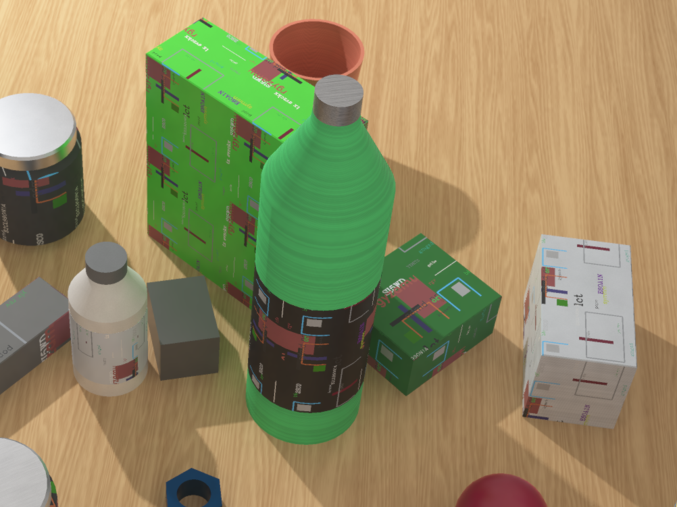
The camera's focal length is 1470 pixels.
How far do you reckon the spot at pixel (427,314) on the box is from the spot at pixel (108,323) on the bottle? ~24.9 centimetres
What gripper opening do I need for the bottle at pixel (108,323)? ~5.6 centimetres
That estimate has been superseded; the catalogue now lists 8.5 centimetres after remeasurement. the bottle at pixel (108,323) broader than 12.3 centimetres no
